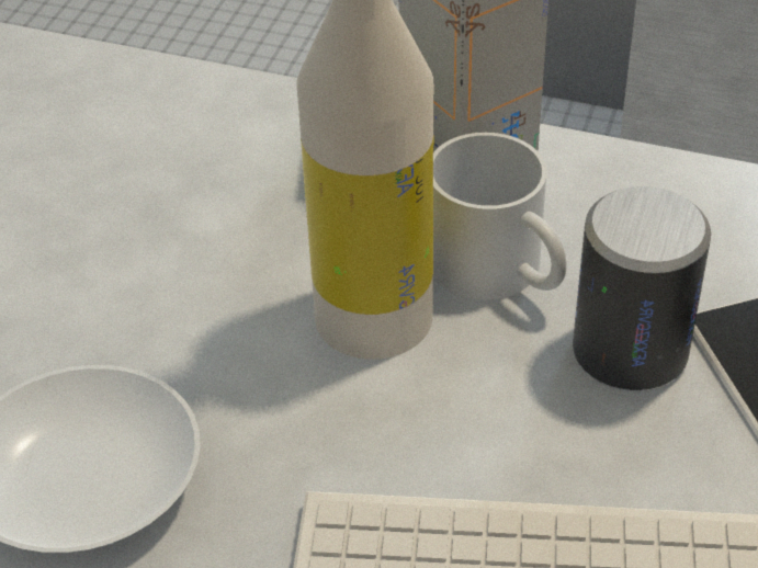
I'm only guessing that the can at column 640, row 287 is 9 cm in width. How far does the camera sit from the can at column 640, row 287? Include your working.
Physical size ≈ 7.1 cm
Endpoints: (580, 278), (699, 298)
Size in pixels = √((699 - 580)² + (298 - 278)²) = 121 px
Focal length ≈ 1460 px
Depth = focal length · physical size / size in pixels = 1460 · 7.1 / 121 = 85.7 cm
